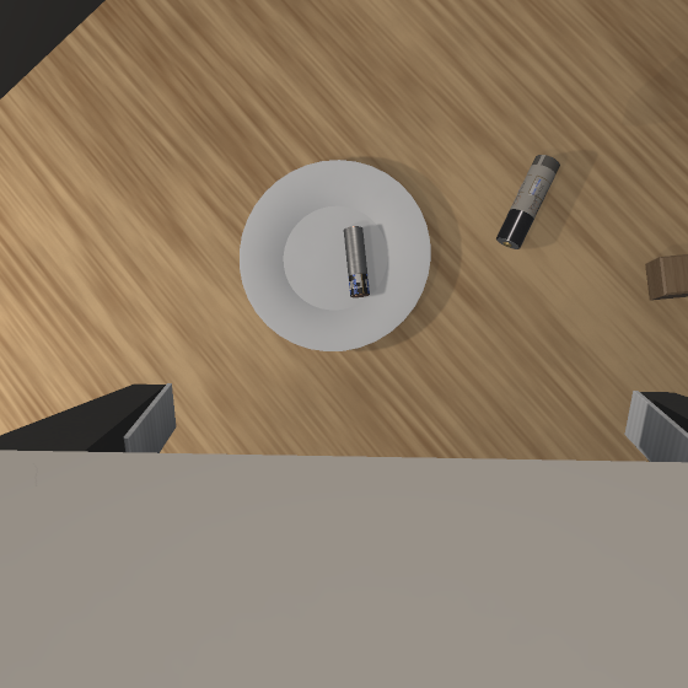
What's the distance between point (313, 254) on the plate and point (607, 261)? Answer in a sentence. It's about 211 millimetres.
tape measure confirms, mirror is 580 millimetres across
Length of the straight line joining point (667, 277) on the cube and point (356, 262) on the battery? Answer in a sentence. I get 206 millimetres.
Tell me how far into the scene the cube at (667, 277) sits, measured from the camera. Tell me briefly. Around 363 millimetres.
